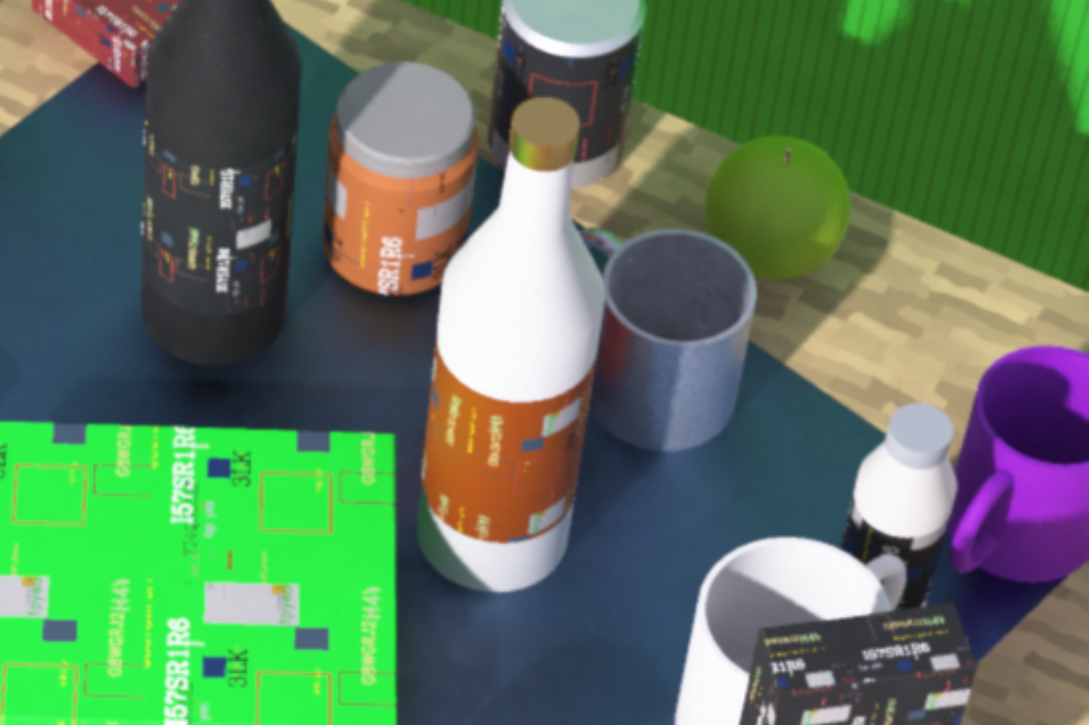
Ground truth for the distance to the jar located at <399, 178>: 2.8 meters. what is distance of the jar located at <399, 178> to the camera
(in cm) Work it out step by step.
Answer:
Distance from the camera ≈ 280.0 cm, as given
So the depth is 280.0 cm.
